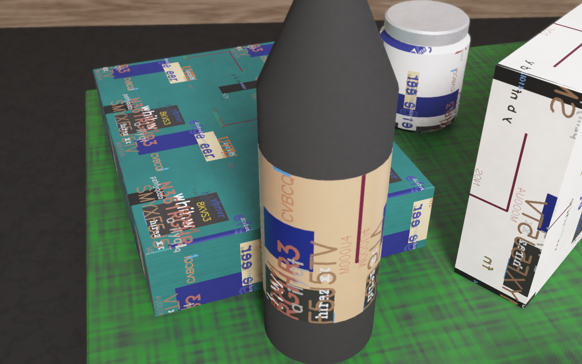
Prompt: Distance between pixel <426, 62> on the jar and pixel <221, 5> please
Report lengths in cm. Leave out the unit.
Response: 239

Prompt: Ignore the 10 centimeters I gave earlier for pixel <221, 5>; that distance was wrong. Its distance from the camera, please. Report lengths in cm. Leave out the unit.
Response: 287

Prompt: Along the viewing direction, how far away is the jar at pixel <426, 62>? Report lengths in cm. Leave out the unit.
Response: 61

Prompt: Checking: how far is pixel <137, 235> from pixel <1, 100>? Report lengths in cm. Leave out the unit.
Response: 214

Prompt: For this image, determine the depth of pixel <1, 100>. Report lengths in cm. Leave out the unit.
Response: 238

